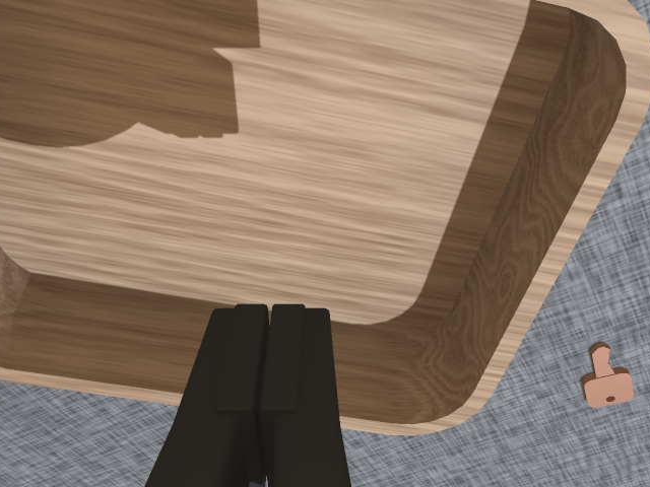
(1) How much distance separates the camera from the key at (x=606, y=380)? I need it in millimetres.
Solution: 268mm
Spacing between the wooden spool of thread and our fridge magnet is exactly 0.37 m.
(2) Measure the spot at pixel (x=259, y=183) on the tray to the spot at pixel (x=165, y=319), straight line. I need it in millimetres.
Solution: 68mm
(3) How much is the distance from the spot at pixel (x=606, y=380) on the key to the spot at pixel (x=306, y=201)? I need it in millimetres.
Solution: 159mm
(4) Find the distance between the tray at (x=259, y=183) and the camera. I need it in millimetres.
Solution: 212mm
